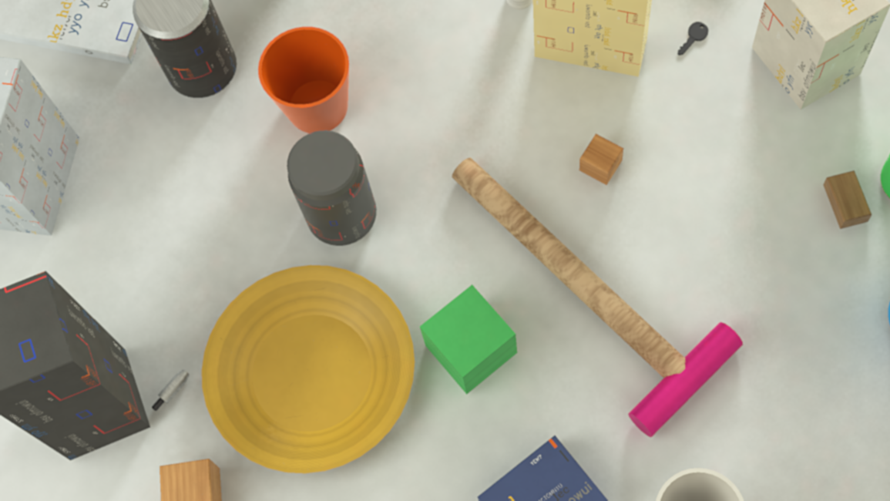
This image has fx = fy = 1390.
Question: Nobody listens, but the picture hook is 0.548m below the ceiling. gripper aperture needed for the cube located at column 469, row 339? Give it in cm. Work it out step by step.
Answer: Distance ≈ 113.3 cm
Endpoints: (440, 363), (498, 314)
Size in pixels = √((498 − 440)² + (363 − 314)²) = 76 px
Real size = distance × size in pixels ÷ focal length = 113.3 × 76 ÷ 1390 = 6.2 cm
